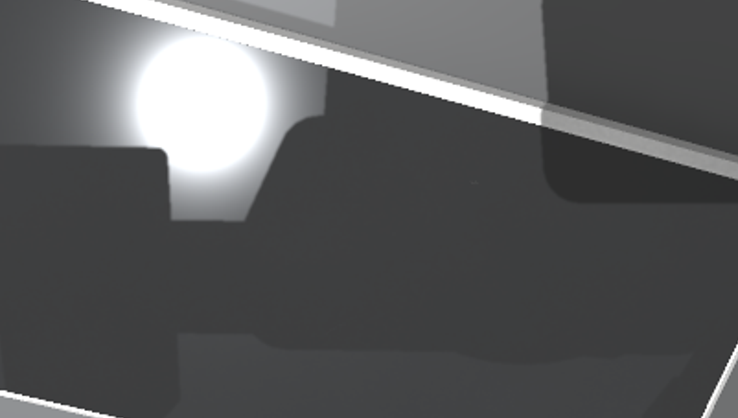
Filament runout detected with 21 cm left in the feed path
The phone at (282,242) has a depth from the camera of 17.1 cm.
